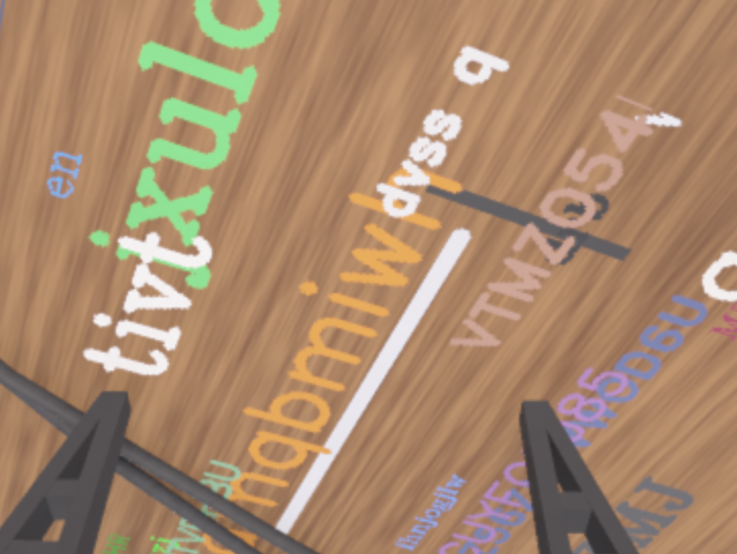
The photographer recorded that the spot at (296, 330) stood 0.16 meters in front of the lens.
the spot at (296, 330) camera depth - 0.16 meters
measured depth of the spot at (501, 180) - 0.14 meters
